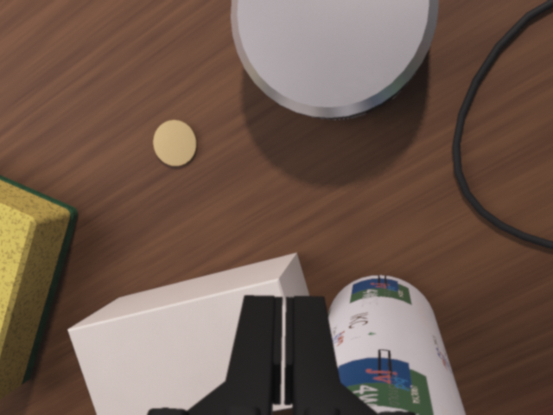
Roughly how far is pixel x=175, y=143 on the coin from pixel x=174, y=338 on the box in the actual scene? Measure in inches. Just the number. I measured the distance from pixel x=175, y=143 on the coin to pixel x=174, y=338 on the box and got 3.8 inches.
3.8

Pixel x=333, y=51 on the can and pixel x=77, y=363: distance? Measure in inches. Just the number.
8.7

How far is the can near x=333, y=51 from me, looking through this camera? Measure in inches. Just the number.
7.7

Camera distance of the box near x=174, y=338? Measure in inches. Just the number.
8.4

